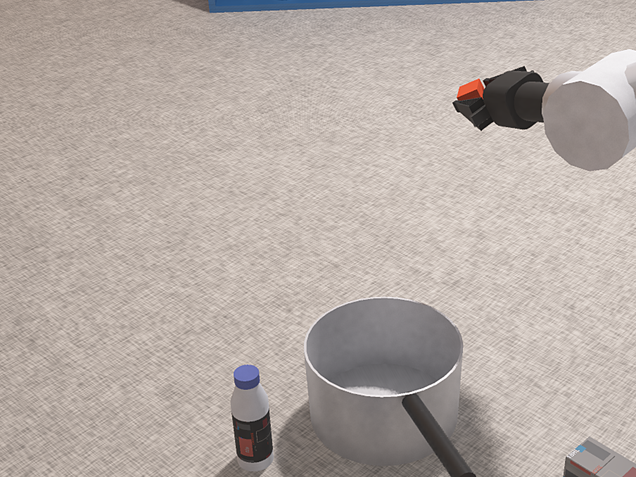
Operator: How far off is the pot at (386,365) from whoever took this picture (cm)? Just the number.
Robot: 135
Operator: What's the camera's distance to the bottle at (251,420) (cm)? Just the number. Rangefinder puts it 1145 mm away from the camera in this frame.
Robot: 114.5
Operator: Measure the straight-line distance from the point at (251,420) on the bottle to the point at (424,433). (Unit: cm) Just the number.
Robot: 21.2
